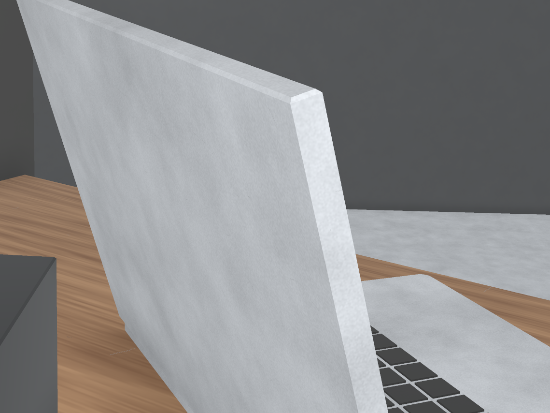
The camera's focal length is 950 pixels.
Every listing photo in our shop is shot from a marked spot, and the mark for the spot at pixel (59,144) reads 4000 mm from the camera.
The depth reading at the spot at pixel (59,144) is 4000 mm.
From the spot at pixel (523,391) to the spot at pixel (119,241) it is 279 mm.
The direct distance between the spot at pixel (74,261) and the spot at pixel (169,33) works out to 3166 mm.
